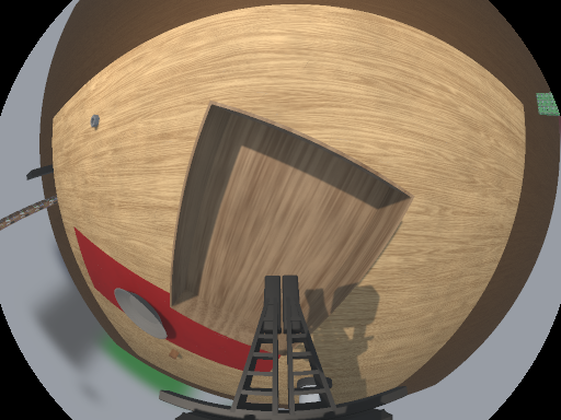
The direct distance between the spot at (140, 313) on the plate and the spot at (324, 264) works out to 442 mm.
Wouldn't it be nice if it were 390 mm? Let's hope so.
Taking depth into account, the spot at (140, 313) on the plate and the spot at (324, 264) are 442 mm apart.
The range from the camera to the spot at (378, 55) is 122 mm.
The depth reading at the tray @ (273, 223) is 189 mm.
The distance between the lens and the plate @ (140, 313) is 302 mm.
